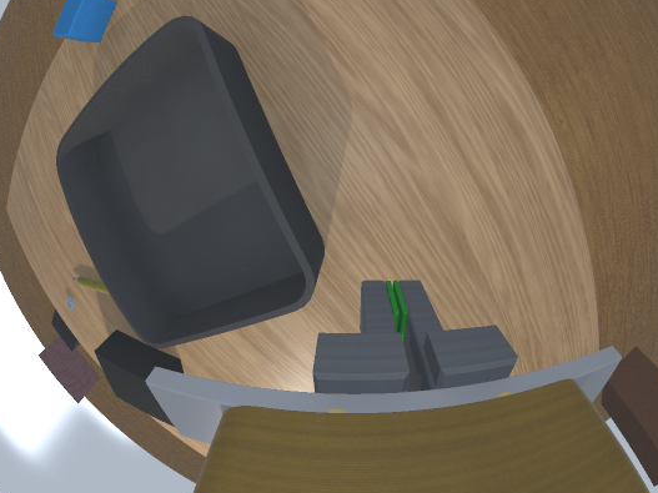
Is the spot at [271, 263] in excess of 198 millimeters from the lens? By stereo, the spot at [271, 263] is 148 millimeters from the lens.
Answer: No
